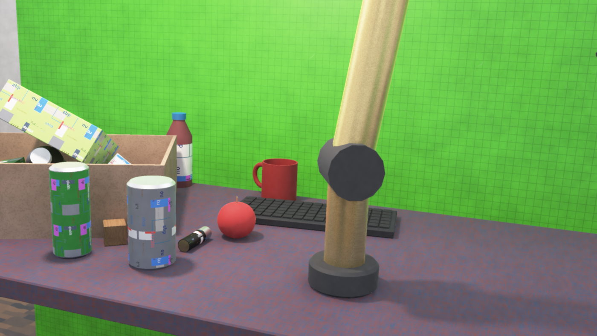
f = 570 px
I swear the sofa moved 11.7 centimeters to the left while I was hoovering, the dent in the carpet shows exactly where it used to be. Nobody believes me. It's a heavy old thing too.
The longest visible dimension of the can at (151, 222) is 13 centimeters.
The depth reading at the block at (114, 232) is 87.5 centimeters.
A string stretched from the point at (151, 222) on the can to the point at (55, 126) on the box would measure 27.3 centimeters.
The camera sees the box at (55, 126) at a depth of 91.1 centimeters.
